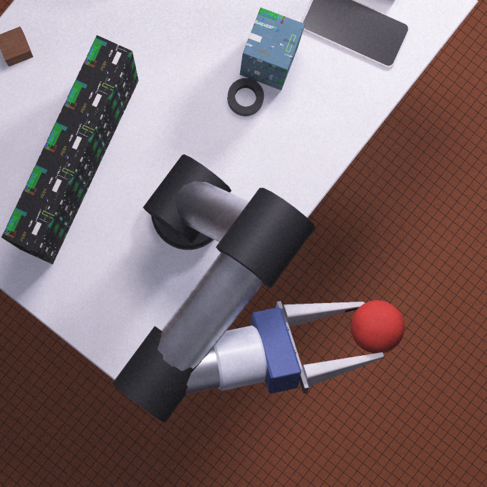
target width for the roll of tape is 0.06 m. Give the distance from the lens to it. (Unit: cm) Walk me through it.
Physical size ≈ 5.3 cm
Endpoints: (227, 97), (263, 97)
Size in pixels = 263 − 227 = 36 px
Focal length ≈ 1300 px
Distance = focal length × physical size ÷ size in pixels = 1300 × 5.3 ÷ 36 = 191.4 cm
